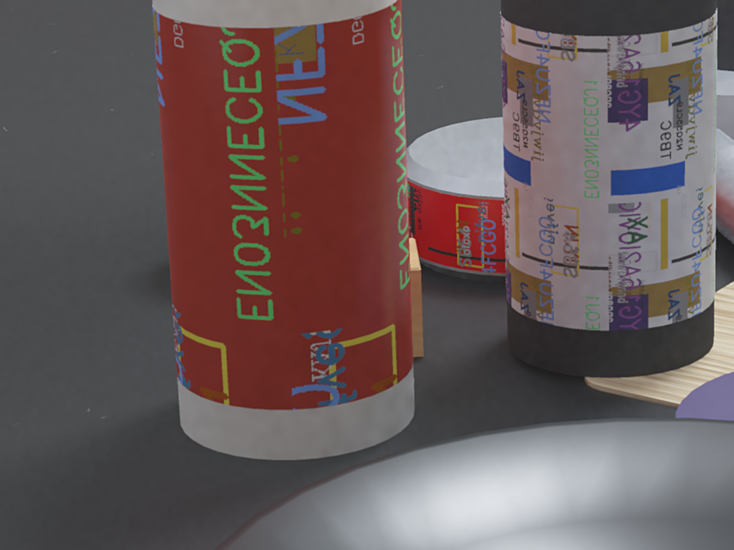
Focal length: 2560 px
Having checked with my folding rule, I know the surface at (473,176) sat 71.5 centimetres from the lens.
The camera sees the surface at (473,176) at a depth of 71.5 centimetres.
